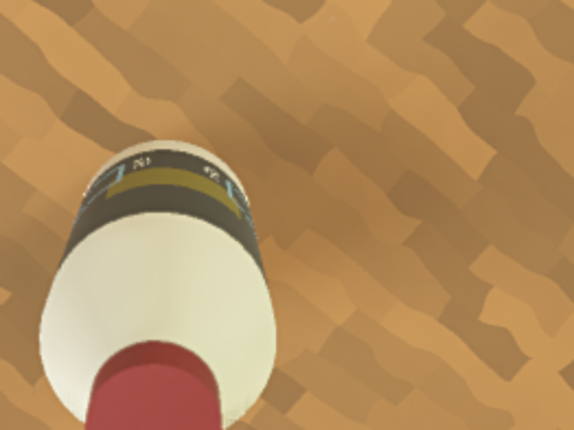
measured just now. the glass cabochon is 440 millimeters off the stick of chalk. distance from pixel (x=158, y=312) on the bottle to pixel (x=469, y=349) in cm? 18.5
